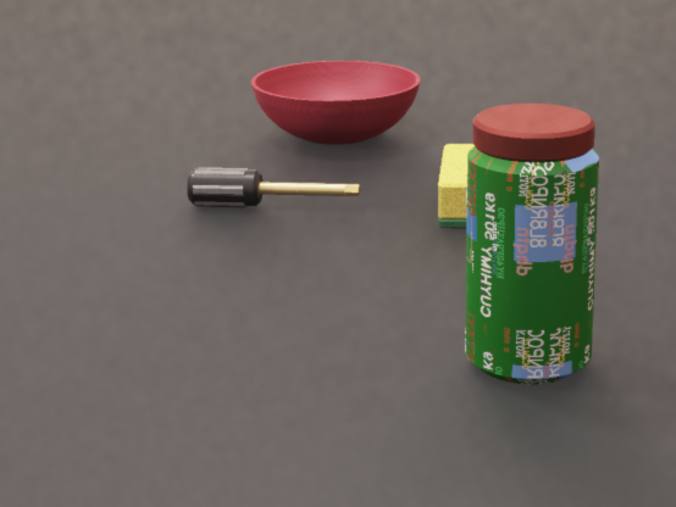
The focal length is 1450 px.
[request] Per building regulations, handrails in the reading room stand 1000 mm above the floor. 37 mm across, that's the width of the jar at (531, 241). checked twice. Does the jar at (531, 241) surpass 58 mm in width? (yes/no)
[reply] no
